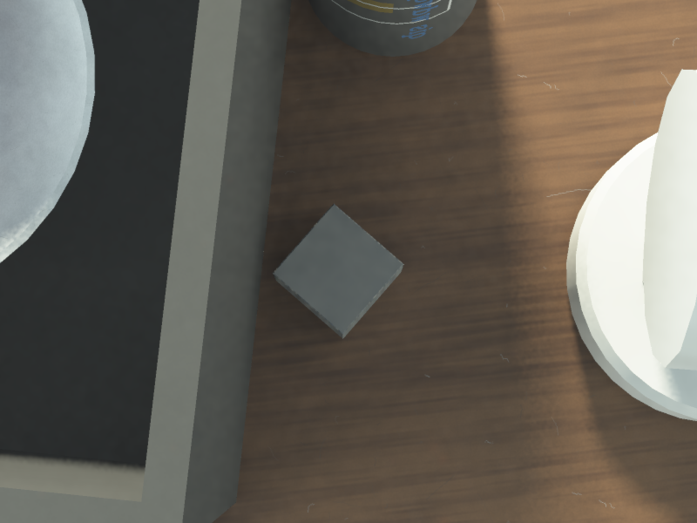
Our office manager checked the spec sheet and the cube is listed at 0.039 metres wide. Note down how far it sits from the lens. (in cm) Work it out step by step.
Physical span ≈ 3.9 cm, as given
Edge pixels: (302, 239), (374, 302)
Apparent span = sqrt((374 - 302)^2 + (302 - 239)^2) = 96 px
Focal length ≈ 1500 px
Distance = focal length * physical span / apparent span = 1500 * 3.9 / 96 = 60.9 cm
